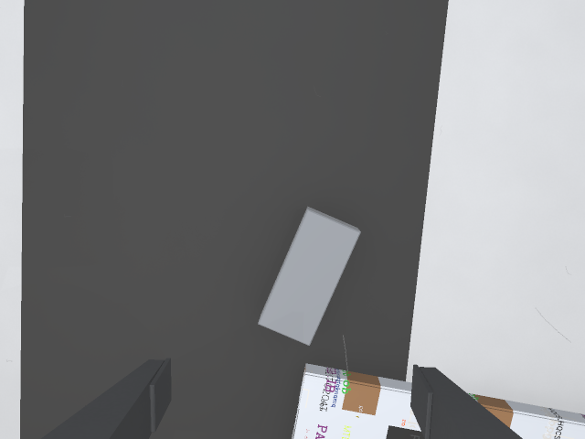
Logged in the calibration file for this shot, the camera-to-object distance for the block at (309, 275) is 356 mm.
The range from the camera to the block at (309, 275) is 356 mm.
